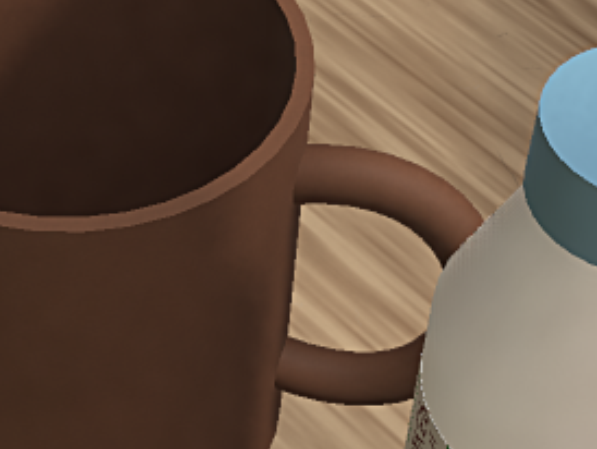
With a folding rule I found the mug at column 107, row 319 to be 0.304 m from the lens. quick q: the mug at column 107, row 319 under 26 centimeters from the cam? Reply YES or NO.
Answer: NO.
